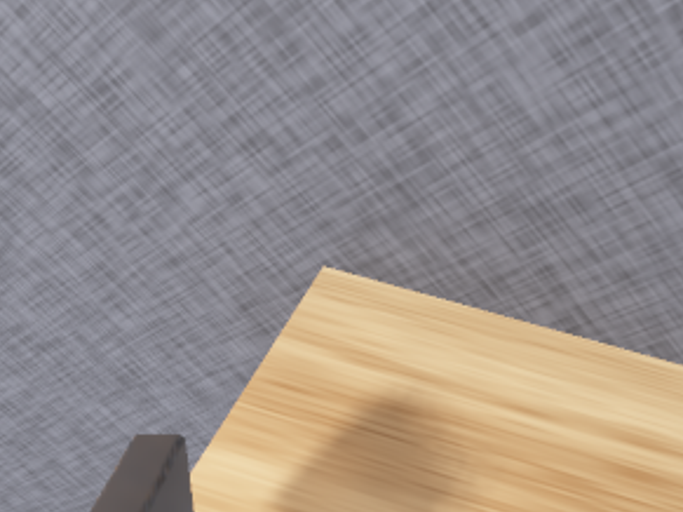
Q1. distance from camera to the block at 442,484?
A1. About 18.3cm.

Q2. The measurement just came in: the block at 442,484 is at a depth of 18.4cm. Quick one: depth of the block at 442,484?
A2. 18.4cm.

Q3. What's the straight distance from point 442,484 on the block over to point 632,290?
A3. About 5.9cm.

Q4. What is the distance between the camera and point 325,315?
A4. About 21.8cm.

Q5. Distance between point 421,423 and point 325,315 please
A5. About 3.7cm.

